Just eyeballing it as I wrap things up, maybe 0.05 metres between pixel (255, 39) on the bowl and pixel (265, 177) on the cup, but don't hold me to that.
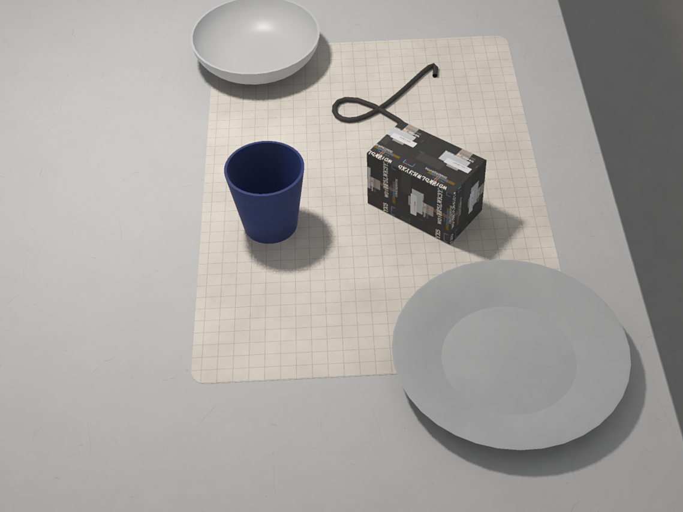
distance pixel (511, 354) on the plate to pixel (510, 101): 0.4 metres
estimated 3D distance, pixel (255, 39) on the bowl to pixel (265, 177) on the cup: 0.31 metres
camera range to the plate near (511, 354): 1.09 metres
